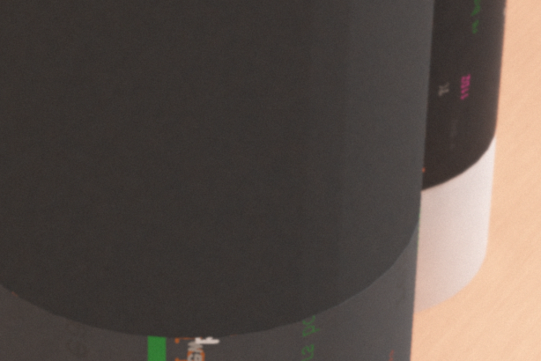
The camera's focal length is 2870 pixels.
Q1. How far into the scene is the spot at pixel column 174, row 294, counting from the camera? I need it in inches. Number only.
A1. 19.4

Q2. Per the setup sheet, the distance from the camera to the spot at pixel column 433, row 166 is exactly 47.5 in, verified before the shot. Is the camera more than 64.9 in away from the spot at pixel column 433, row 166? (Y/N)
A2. N

